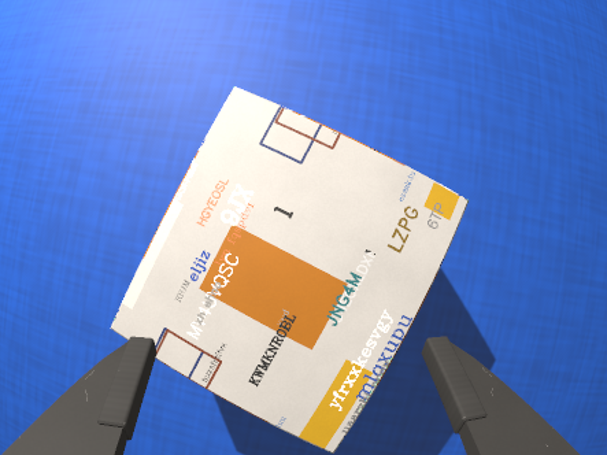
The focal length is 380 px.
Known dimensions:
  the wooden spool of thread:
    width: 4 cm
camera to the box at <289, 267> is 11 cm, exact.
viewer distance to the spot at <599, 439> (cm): 17
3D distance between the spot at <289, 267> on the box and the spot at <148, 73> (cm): 16
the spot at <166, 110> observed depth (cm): 19
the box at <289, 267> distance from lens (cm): 11
